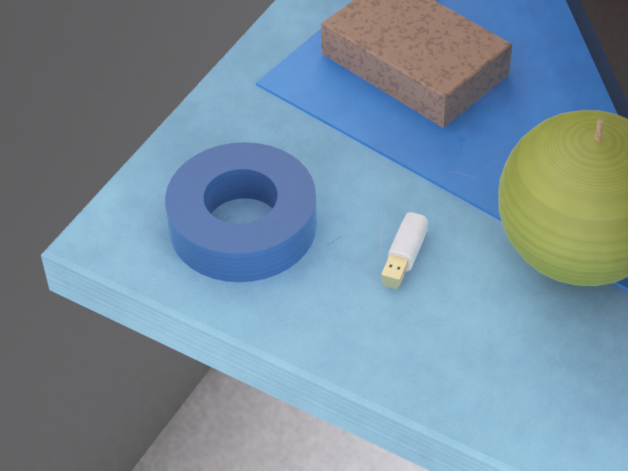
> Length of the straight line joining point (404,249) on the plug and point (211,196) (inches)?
They're about 3.5 in apart.
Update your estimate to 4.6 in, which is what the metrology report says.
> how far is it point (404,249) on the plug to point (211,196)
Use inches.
I get 4.6 in.
